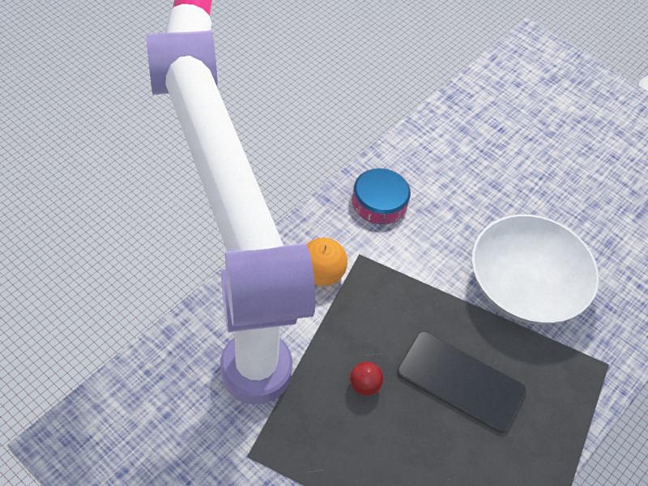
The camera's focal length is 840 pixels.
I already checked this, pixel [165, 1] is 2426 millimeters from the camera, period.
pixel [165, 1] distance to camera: 2426 millimeters
